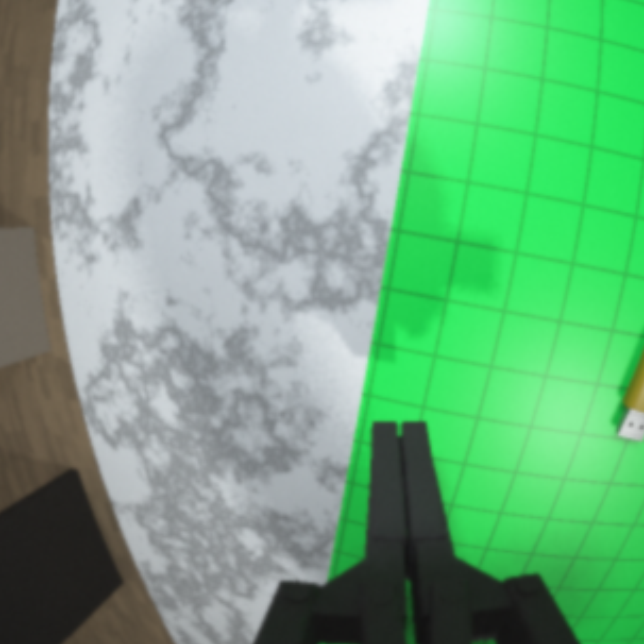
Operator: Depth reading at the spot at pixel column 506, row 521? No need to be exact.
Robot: Approximately 0.17 metres.
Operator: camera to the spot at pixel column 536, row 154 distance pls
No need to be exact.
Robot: Approximately 0.14 metres.
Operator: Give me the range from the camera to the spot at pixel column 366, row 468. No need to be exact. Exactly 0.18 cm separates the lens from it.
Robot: Roughly 0.18 metres. The 0.18 cm figure must have the wrong number or unit.
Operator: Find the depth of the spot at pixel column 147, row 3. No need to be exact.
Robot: Approximately 0.17 metres.
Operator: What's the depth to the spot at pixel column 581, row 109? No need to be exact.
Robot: Approximately 0.13 metres.
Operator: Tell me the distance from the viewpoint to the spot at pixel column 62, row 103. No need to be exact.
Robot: Approximately 0.19 metres.
